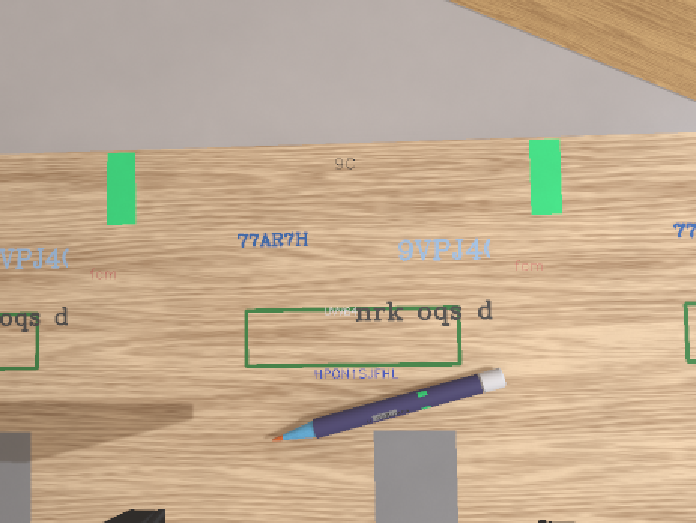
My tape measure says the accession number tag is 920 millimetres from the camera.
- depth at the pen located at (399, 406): 253 millimetres.
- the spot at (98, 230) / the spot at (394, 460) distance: 197 millimetres.
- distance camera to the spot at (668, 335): 248 millimetres.
